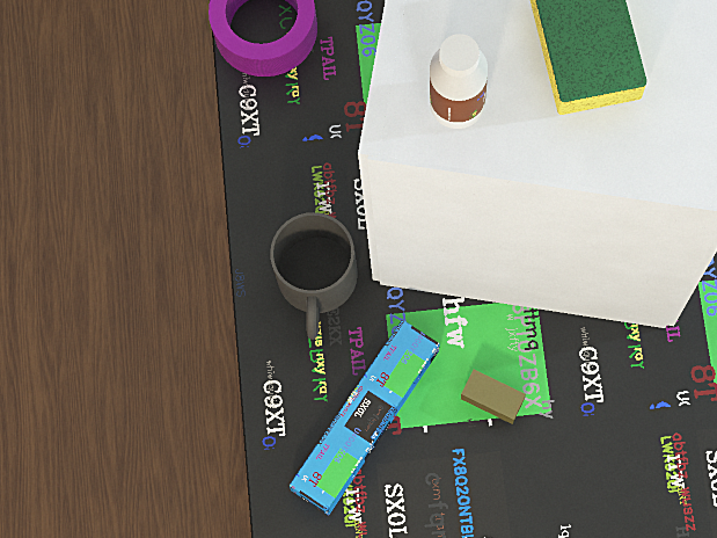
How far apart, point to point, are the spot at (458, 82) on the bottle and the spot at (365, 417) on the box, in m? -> About 0.49m.
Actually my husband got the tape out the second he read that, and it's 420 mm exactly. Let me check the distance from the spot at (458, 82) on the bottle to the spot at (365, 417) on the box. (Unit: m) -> I get 0.42m.
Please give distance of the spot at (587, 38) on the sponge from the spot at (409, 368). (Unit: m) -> I get 0.4m.
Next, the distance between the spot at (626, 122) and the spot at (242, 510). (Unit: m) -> 1.12m
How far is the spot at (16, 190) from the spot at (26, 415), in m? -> I get 0.3m.
